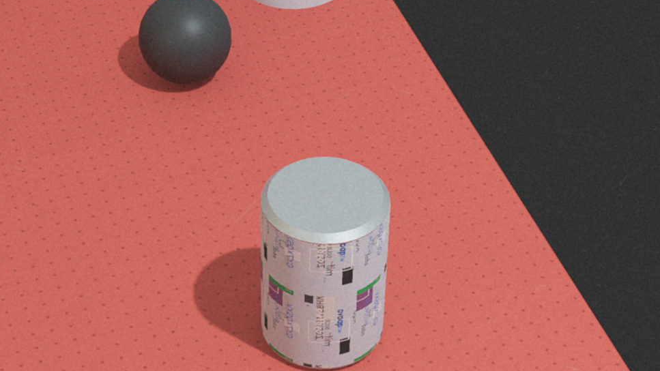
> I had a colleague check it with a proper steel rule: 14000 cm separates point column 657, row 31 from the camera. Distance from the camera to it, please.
I think there's been a mix-up: it looks like 288.1 cm, not 14000 cm.
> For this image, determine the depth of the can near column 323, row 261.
approximately 92.9 cm
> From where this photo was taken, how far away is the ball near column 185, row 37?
approximately 115.3 cm
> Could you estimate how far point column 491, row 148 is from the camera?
approximately 263.5 cm
